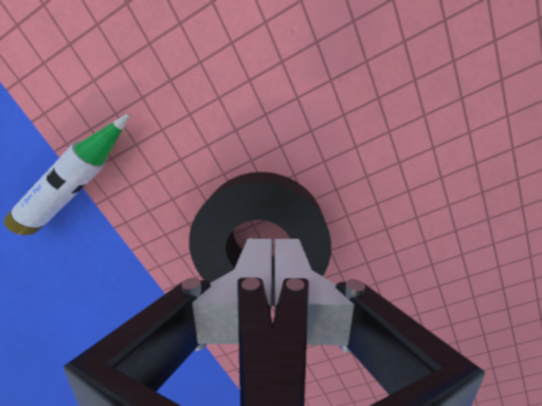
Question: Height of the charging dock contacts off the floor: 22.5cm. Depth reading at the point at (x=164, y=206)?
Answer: Its depth is about 13.1cm.

